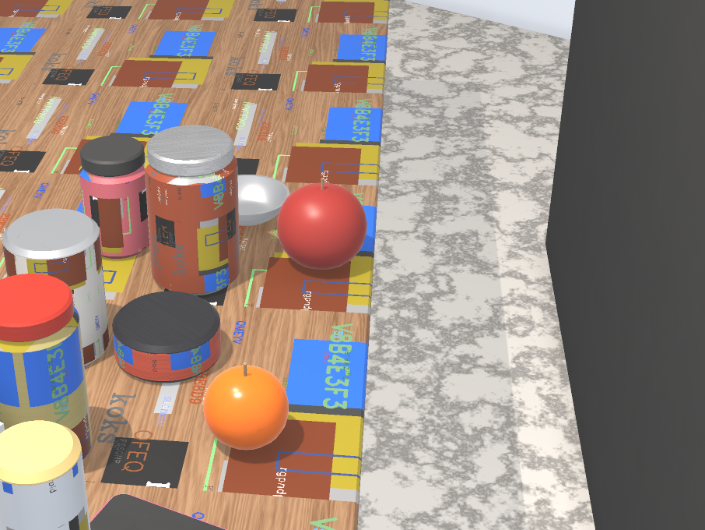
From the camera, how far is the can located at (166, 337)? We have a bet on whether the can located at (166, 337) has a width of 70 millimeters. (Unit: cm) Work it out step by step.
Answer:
Real size ≈ 8.3 cm
Opposite edges: (113, 337), (220, 337)
Size in pixels = 220 - 113 = 107 px
Focal length ≈ 1220 px
Depth = focal length · real size / size in pixels = 1220 · 8.3 / 107 = 94.6 cm
